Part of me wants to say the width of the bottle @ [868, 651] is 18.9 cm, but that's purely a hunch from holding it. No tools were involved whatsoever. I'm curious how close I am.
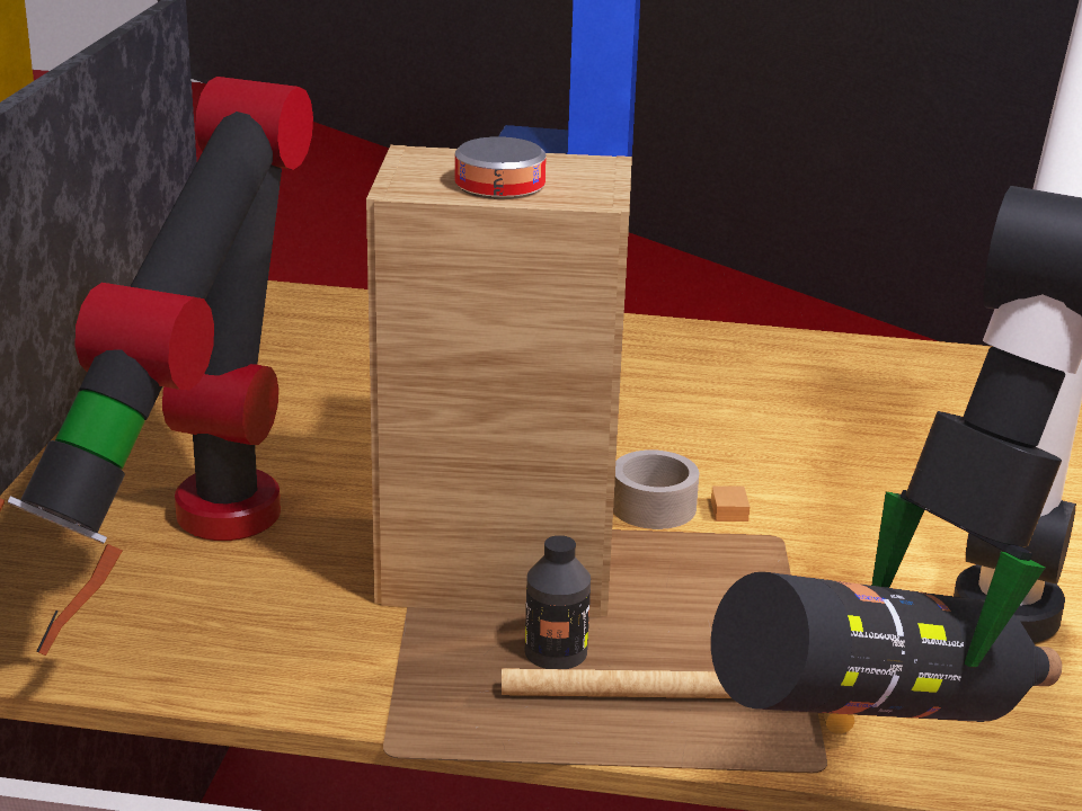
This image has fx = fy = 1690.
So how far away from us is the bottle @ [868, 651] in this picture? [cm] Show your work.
Physical size ≈ 8.5 cm
Edges: (878, 716), (894, 588)
Apparent size = √((894 - 878)² + (716 - 588)²) = 129 px
Distance = focal length · physical size / apparent size = 1690 · 8.5 / 129 = 111.4 cm
